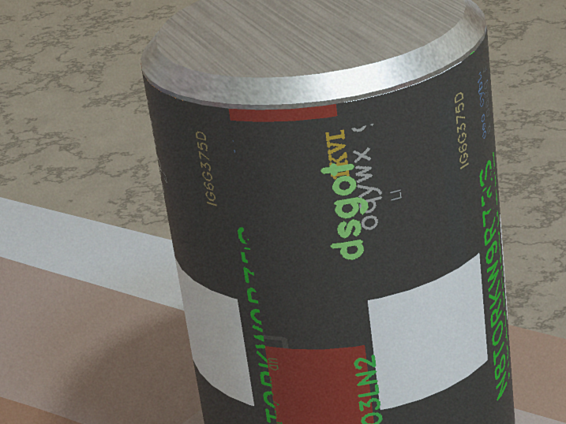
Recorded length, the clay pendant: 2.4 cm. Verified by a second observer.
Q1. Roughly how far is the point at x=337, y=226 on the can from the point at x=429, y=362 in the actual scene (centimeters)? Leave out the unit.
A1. 4

